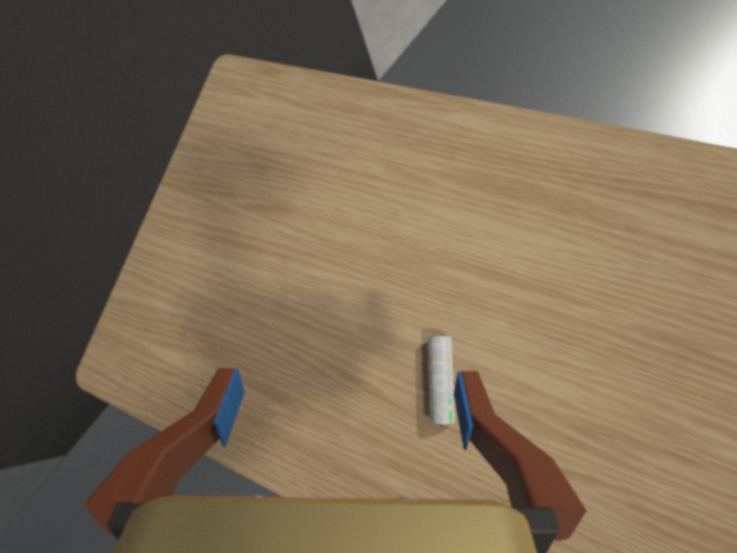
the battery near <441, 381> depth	9 in
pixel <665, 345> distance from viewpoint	9 in
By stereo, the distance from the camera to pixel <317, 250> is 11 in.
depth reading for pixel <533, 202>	10 in
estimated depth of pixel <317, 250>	11 in
